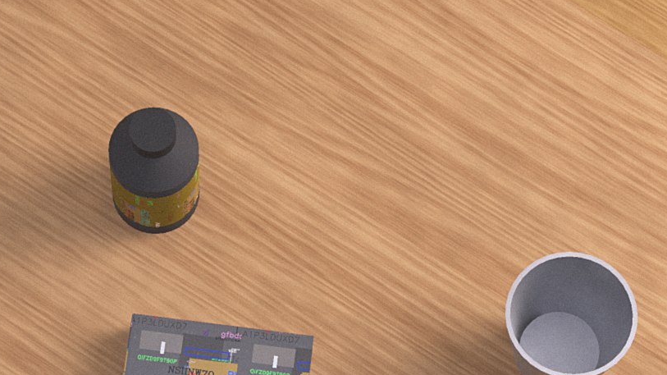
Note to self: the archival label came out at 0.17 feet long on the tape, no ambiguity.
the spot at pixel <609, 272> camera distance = 6.9 feet
